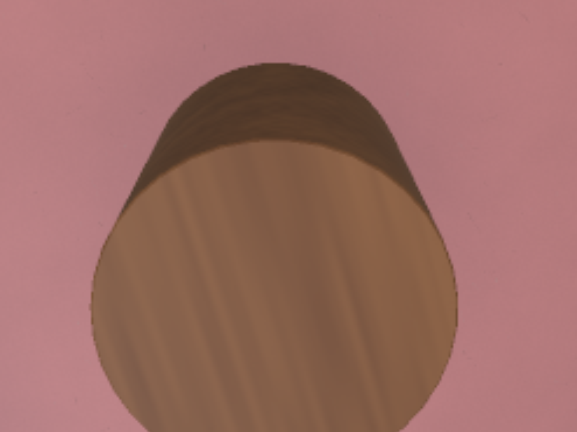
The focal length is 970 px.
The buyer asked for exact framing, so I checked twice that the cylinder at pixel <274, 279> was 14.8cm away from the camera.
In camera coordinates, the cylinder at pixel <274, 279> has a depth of 14.8cm.
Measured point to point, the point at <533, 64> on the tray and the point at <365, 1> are 3.9cm apart.
